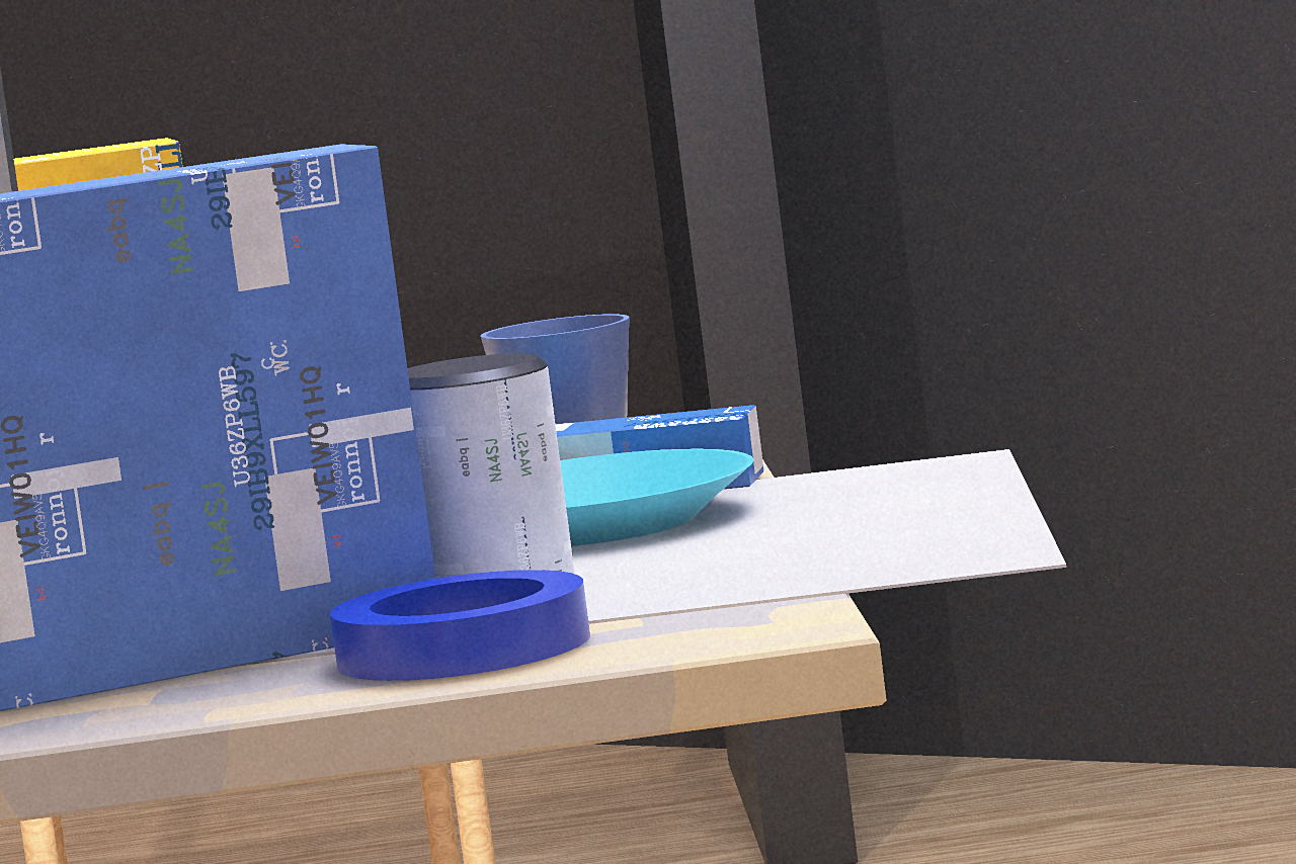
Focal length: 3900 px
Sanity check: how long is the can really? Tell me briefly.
About 0.1 m.
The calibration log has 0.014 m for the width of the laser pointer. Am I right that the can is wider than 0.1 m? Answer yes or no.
No
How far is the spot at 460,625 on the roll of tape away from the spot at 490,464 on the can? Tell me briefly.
That's roughly 0.14 m.
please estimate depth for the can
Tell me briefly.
The camera is 1.75 m from the can.
